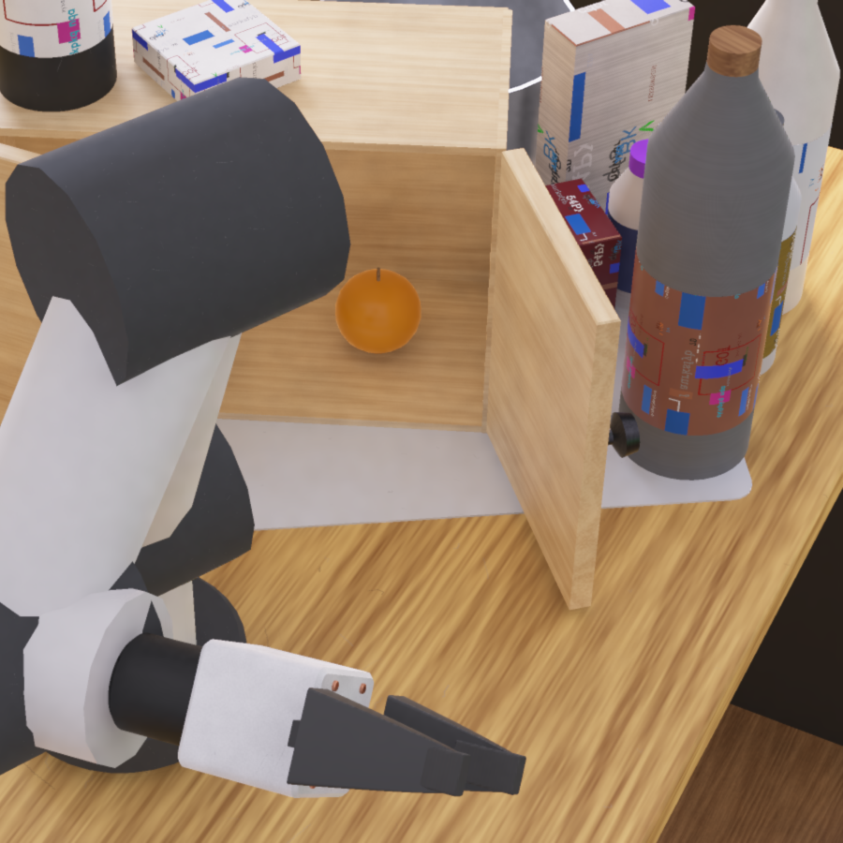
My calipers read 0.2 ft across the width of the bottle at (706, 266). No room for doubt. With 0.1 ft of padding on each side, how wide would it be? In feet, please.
0.4 ft
